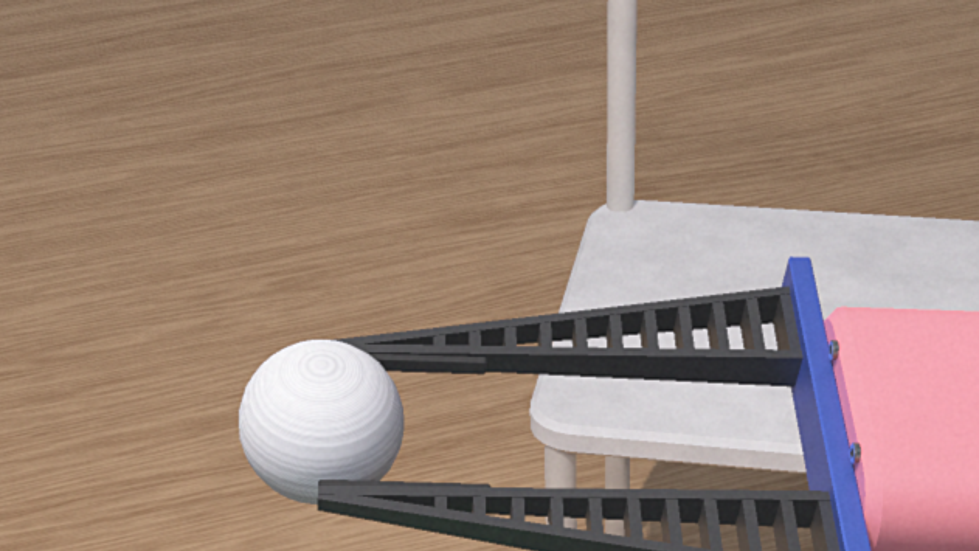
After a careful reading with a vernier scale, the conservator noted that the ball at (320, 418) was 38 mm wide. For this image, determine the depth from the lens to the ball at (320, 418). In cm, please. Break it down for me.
Physical span = 3.8 cm (as stated)
Opposite edges: (244, 447), (396, 389)
Span in the image = √((396 - 244)² + (447 - 389)²) = 163 px
Focal length ≈ 1840 px
Distance from the camera = focal length × physical span / span in the image = 1840 × 3.8 / 163 = 42.9 cm
